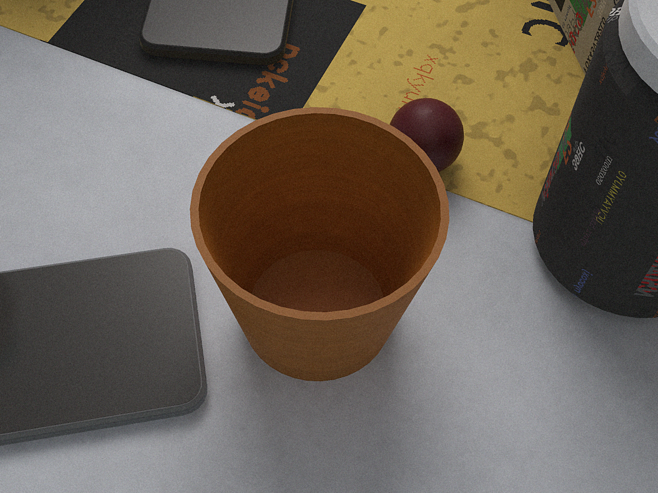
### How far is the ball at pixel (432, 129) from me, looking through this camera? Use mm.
It's about 392 mm away.

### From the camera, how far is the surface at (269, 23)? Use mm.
459 mm from the camera.

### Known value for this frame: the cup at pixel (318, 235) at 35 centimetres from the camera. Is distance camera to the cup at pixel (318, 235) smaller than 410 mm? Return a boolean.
True

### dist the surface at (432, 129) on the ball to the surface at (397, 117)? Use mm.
17 mm

